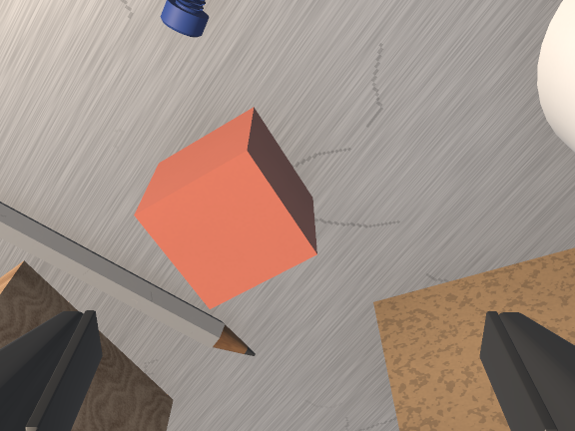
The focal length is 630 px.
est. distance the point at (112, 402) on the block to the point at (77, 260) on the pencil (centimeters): 3.9
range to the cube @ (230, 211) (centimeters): 12.7
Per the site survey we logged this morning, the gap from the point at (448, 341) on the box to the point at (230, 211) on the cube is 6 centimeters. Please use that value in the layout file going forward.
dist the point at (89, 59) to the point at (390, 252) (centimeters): 8.5
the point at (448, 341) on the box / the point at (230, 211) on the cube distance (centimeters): 6
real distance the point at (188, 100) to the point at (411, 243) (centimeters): 6.6
